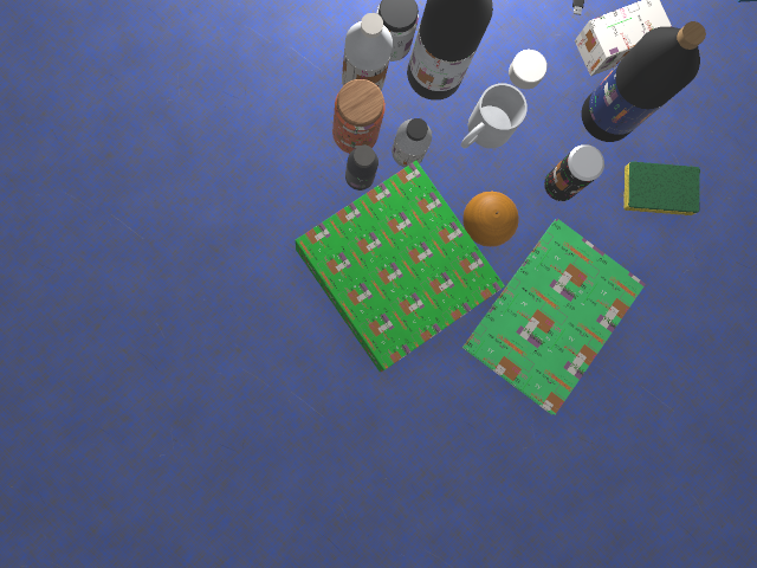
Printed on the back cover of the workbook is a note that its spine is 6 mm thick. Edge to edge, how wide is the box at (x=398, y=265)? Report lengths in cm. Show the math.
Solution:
Depth: about 122.5 cm
Opposite edges: (336, 307), (459, 223)
Size in pixels = sqrt((459 - 336)^2 + (307 - 223)^2) = 149 px
Focal length: about 860 px
Physical size = depth * size in pixels / focal length = 122.5 * 149 / 860 = 21.2 cm
